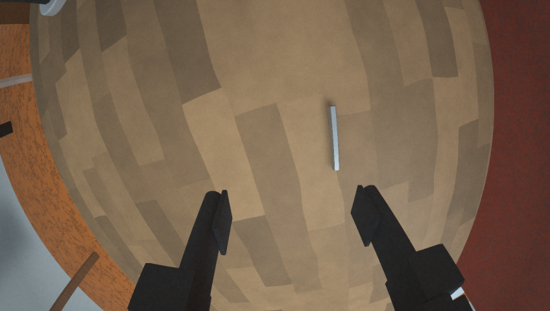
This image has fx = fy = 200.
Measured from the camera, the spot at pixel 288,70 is 165 mm away.
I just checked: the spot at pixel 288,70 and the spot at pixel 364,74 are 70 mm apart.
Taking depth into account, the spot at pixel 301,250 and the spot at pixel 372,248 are 102 mm apart.
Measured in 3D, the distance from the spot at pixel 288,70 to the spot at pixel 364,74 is 70 mm.
